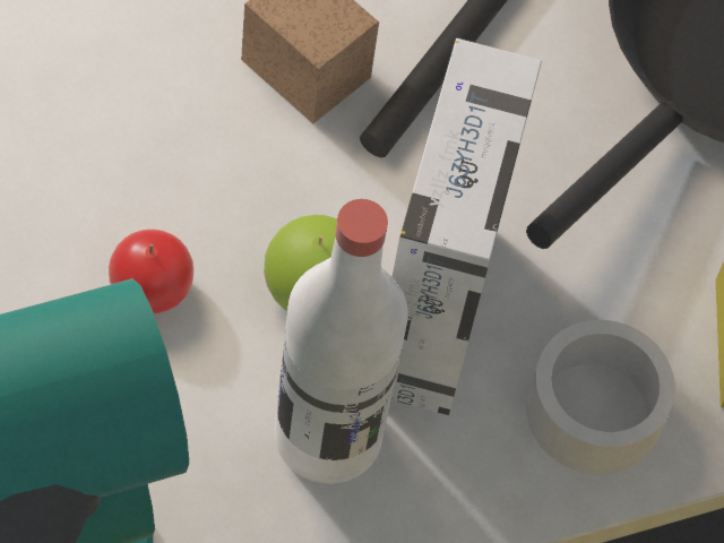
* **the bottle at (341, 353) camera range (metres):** 1.5
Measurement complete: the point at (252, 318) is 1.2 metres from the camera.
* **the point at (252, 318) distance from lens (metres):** 1.2
